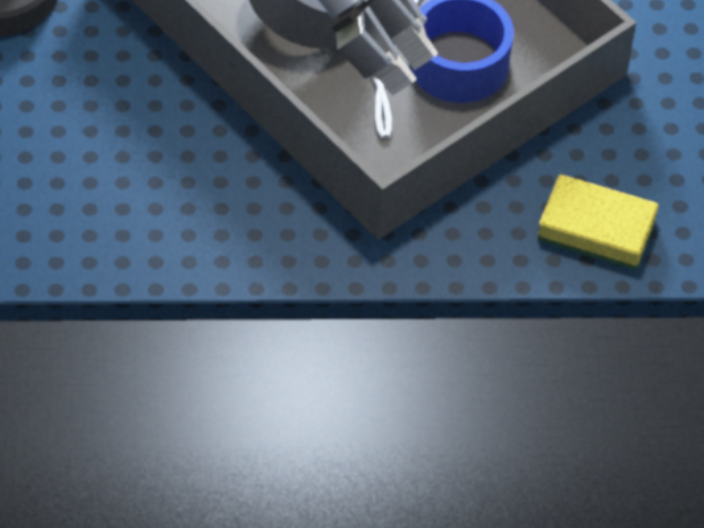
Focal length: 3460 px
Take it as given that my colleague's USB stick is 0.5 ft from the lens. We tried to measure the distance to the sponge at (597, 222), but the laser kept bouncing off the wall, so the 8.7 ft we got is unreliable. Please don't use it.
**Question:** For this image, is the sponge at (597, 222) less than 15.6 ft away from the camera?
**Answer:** Yes.

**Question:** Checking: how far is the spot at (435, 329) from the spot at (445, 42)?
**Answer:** About 2.1 ft, straight-line.

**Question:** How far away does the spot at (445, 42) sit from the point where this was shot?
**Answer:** It's roughly 10.5 ft from the lens.

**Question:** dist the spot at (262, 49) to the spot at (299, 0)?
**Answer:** It's about 0.3 ft.

